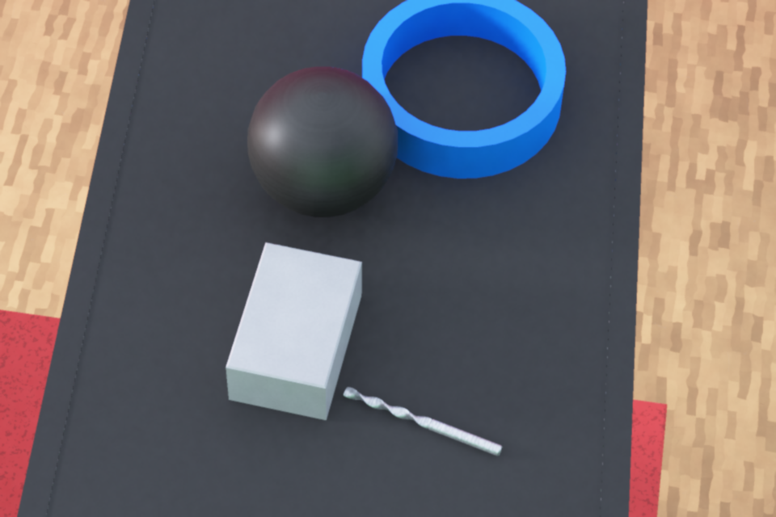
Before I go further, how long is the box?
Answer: around 2.7 inches
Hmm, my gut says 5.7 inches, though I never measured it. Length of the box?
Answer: My estimate is 2.7 inches.
